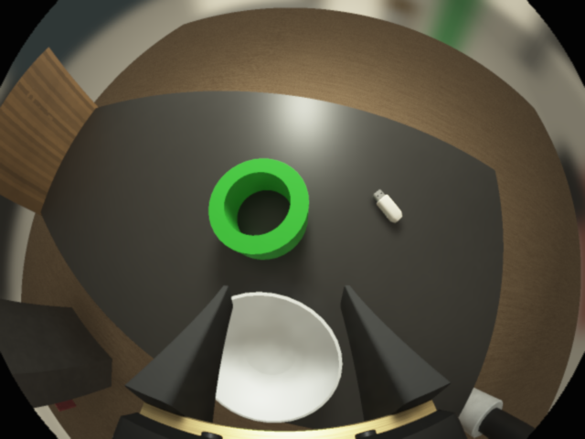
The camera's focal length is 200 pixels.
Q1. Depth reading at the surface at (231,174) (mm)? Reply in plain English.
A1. The surface at (231,174) is at a depth of 228 millimetres.

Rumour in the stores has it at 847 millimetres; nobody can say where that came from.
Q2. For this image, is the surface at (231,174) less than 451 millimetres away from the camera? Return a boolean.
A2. true

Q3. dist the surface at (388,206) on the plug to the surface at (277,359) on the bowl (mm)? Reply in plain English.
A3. Taking depth into account, the surface at (388,206) on the plug and the surface at (277,359) on the bowl are 239 millimetres apart.

